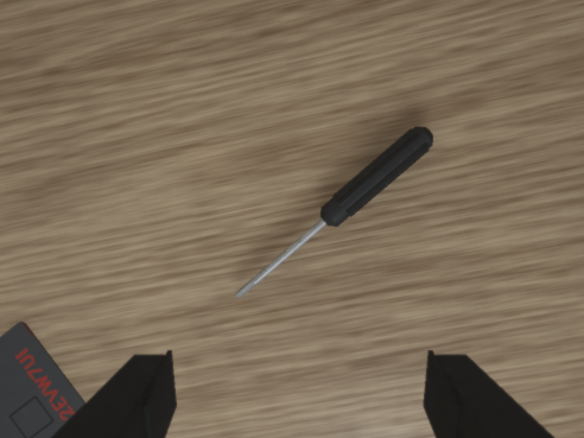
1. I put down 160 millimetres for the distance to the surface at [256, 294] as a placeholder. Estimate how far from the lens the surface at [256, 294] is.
about 201 millimetres
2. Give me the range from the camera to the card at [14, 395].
about 213 millimetres
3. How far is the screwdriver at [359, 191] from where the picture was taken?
about 182 millimetres
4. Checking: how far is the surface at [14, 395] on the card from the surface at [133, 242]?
about 98 millimetres
